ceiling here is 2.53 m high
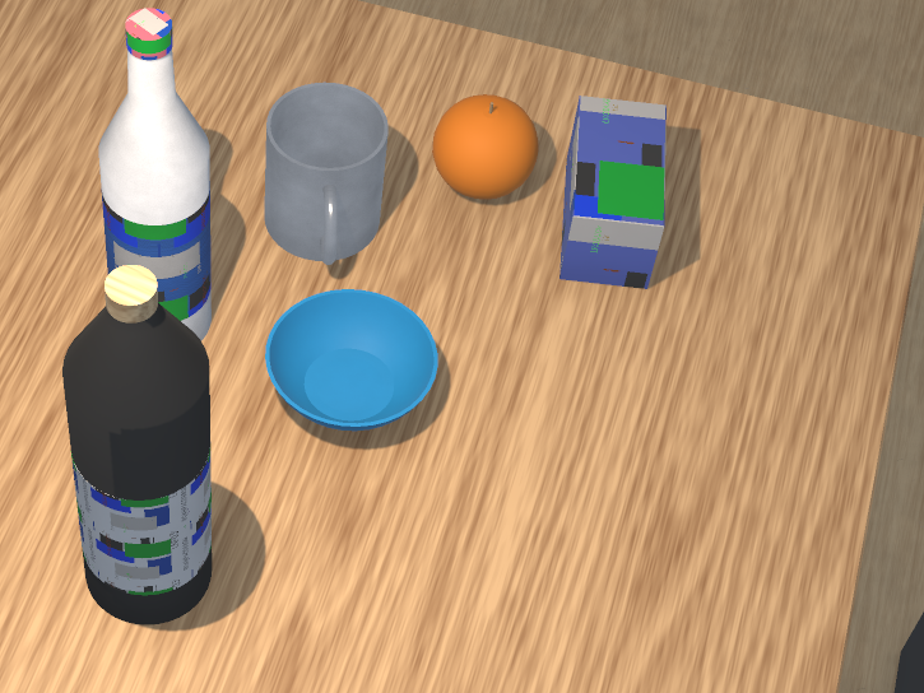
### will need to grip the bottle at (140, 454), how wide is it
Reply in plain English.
Looks like 0.085 m.

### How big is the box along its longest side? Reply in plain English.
My estimate is 0.147 m.

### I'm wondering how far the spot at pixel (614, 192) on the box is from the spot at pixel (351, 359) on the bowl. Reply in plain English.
I'd say 0.237 m.

